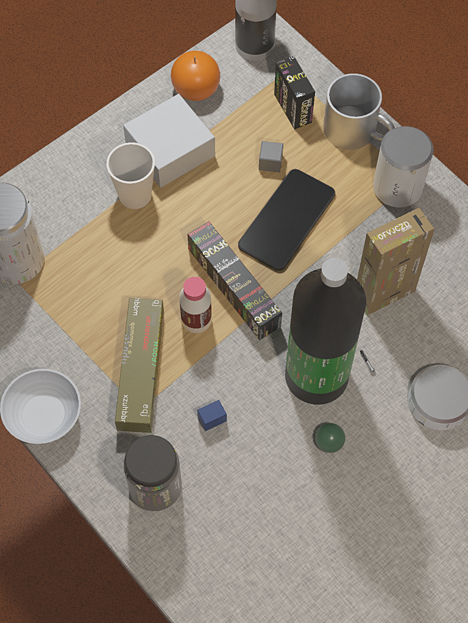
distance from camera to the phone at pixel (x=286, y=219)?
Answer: about 1.73m
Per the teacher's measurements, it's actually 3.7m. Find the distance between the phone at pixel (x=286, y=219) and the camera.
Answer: 3.7m
